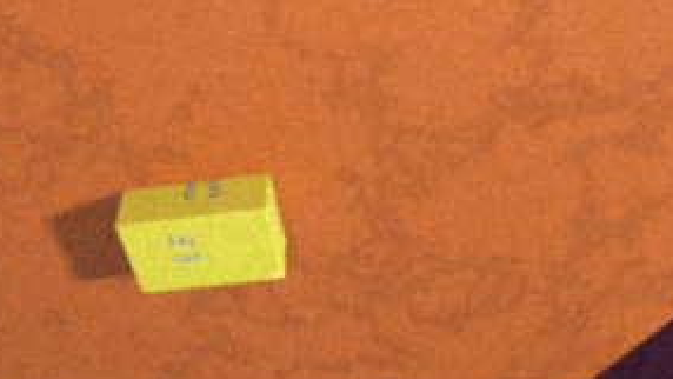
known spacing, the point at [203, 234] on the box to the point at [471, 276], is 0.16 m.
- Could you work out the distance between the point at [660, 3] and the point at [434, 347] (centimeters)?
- Approximately 24.6cm.
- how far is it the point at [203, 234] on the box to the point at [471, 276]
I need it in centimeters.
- 16cm.
